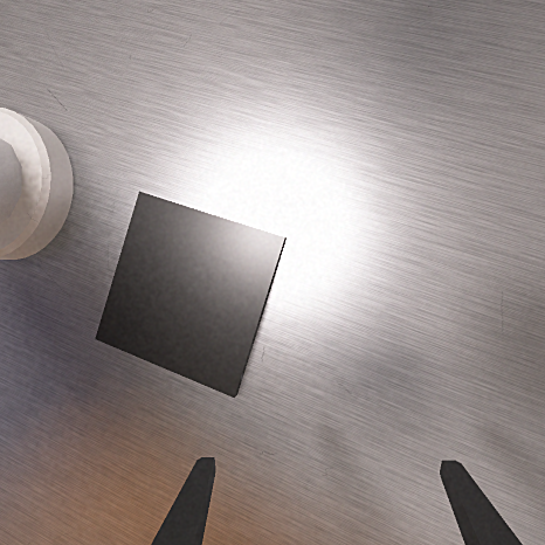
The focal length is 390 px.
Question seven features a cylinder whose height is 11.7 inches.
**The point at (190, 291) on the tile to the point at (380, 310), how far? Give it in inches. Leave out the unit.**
4

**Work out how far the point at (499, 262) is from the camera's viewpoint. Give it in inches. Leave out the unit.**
7.1

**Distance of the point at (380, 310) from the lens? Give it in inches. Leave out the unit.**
7.6

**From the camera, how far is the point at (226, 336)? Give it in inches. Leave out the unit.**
8.2

